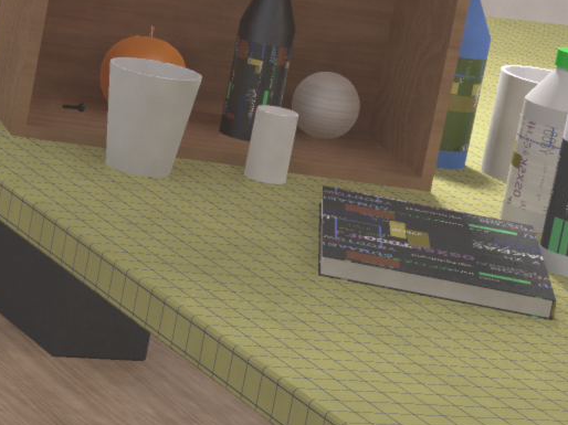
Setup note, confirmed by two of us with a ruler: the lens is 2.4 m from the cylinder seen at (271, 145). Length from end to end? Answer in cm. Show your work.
Depth = 240.0 cm, as given
Endpoints: (263, 182), (278, 107)
Size in the image = √((278 - 263)² + (182 - 107)²) = 76 px
Focal length ≈ 2990 px
True size = depth × size in the image / focal length = 240.0 × 76 / 2990 = 6.1 cm
